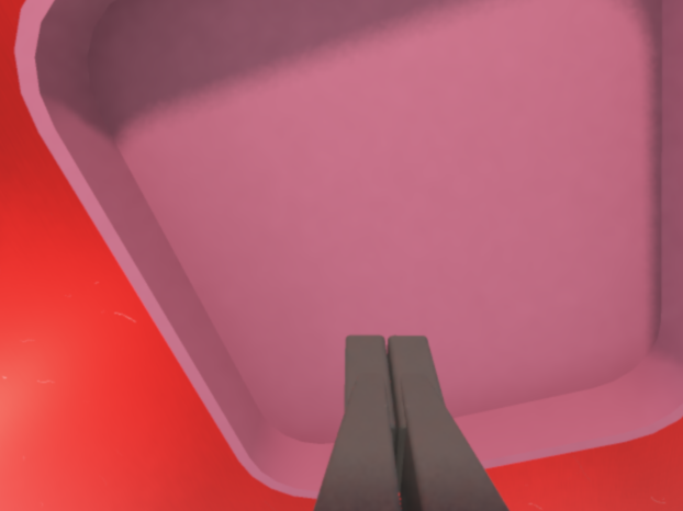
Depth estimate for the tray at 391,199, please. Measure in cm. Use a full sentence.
Along the camera's viewing axis, the tray at 391,199 is 23 centimeters out.

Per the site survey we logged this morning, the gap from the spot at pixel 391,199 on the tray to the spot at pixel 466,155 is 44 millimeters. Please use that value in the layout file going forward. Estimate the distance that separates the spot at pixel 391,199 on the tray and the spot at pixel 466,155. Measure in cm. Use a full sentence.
The spot at pixel 391,199 on the tray and the spot at pixel 466,155 are 4.4 centimeters apart.

